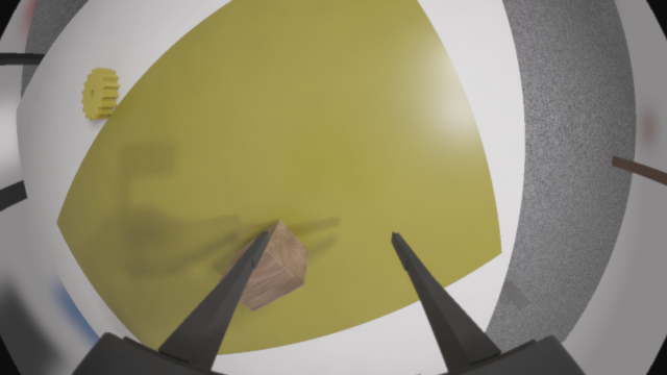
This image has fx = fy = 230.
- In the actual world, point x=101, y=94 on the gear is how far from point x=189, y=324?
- 229 millimetres.
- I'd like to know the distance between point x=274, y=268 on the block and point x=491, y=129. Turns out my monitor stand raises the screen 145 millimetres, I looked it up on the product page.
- 204 millimetres.
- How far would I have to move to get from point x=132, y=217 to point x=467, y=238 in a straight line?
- 349 millimetres.
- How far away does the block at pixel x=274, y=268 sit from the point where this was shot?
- 139 millimetres.
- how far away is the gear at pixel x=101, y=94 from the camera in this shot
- 120 millimetres.
